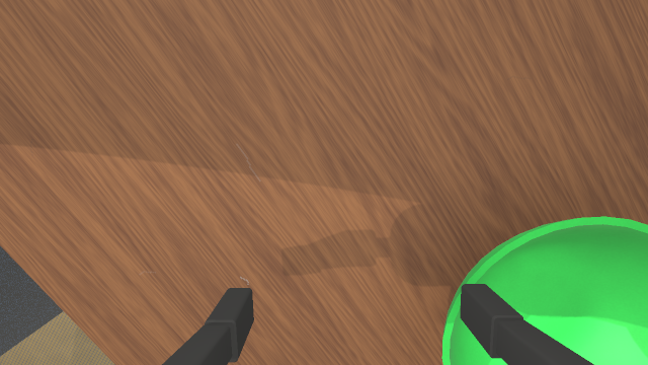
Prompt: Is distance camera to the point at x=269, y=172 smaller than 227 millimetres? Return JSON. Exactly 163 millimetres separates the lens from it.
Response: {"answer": true}

